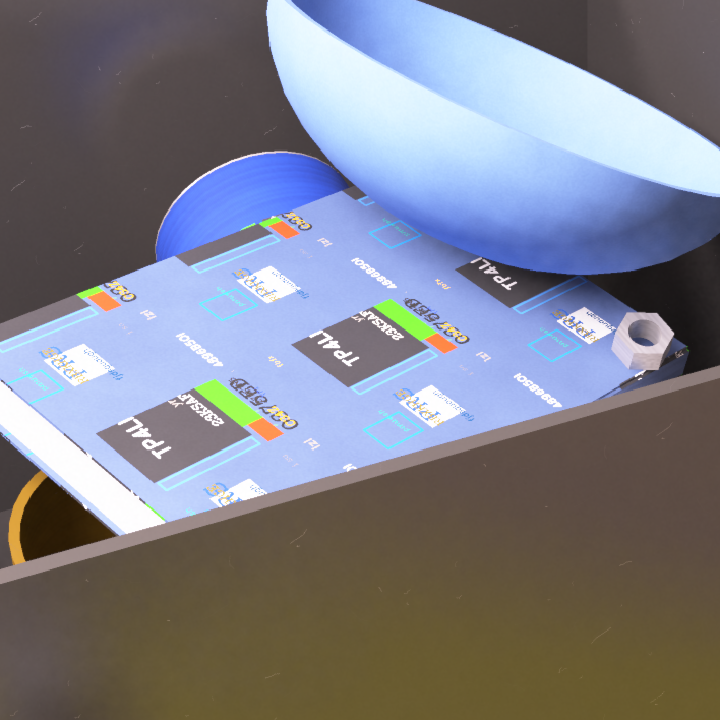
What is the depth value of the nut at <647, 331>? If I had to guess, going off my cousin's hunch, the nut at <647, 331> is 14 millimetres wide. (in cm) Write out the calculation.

Real span ≈ 1.7 cm
Edges: (618, 327), (667, 355)
Span in pixels = sqrt((667 - 618)^2 + (355 - 327)^2) = 56 px
Focal length ≈ 1880 px
Depth = focal length * real span / span in pixels = 1880 * 1.7 / 56 = 57.1 cm
